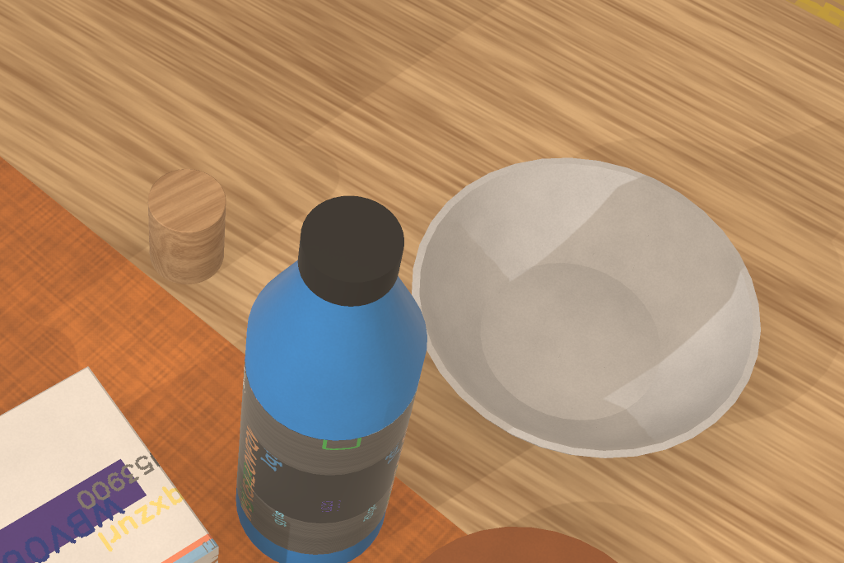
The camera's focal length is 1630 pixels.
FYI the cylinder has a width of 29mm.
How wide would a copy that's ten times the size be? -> 290mm.
